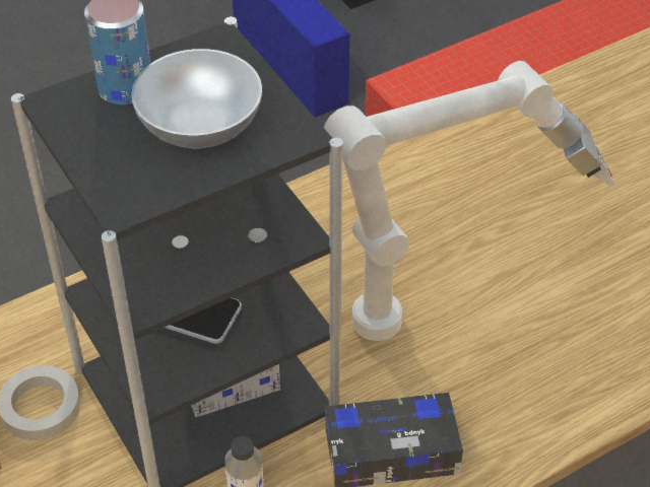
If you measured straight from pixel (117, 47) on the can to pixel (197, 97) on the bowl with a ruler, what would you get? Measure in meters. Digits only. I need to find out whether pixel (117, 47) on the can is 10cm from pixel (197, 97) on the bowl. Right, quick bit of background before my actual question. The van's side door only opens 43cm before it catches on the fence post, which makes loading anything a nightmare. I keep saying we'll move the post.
0.12
